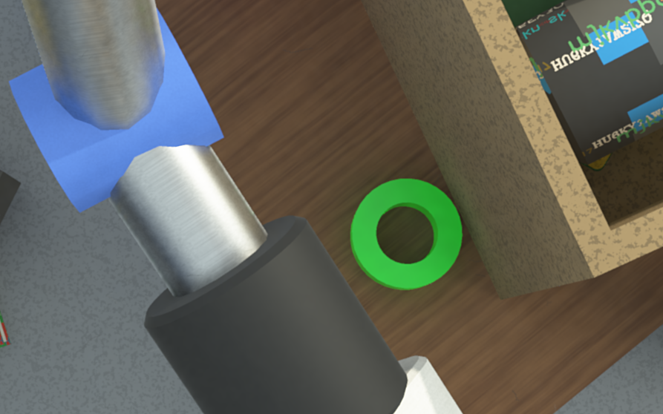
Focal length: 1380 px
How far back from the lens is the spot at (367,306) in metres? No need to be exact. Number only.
0.73
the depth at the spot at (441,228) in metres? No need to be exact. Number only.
0.72
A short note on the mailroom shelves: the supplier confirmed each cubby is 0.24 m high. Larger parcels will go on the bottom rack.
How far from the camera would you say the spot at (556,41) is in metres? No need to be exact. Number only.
0.58
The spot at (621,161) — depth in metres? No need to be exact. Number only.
0.74
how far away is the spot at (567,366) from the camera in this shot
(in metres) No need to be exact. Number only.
0.73
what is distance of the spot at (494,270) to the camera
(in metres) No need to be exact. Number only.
0.71
